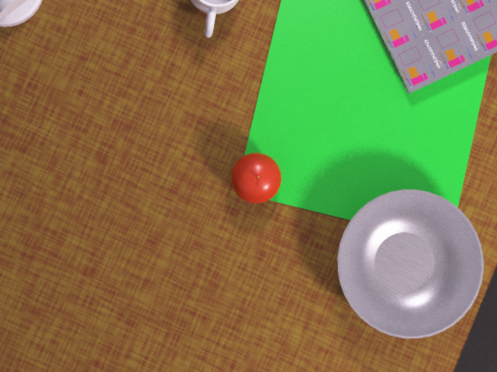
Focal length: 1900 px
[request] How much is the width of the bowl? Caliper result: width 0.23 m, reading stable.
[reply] 0.23 m
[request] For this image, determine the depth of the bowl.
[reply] 3.06 m from the camera.
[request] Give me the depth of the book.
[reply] 3.1 m.
